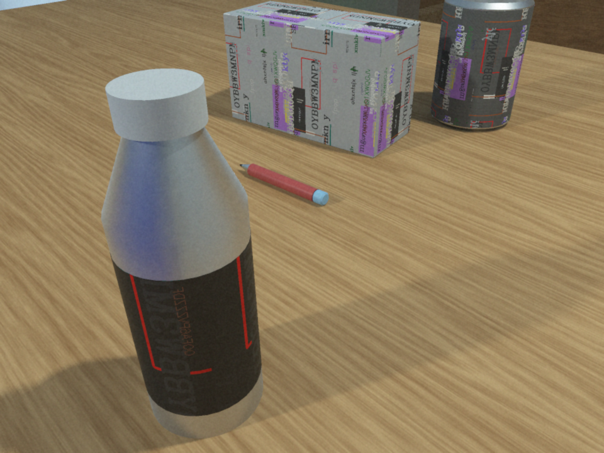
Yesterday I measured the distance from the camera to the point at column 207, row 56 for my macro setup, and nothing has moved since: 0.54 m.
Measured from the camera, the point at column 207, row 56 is 0.54 m away.
